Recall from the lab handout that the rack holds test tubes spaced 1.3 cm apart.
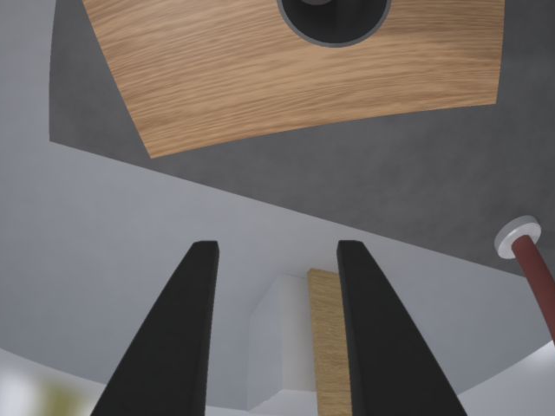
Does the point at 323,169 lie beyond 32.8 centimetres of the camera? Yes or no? Yes.
